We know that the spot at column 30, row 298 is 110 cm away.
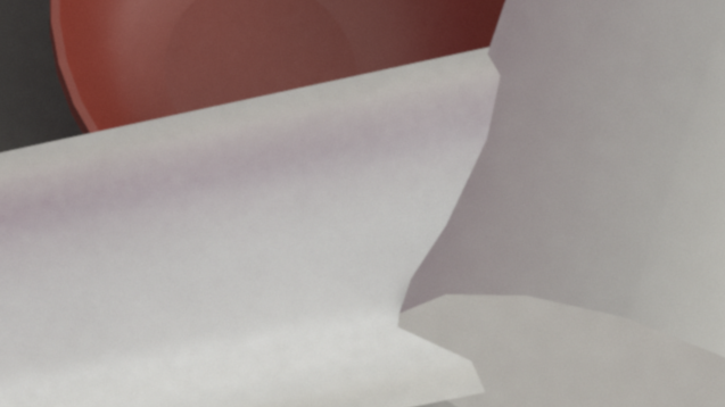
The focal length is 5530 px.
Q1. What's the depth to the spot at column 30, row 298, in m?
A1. 1.1

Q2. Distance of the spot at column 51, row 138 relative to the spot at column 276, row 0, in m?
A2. 0.08

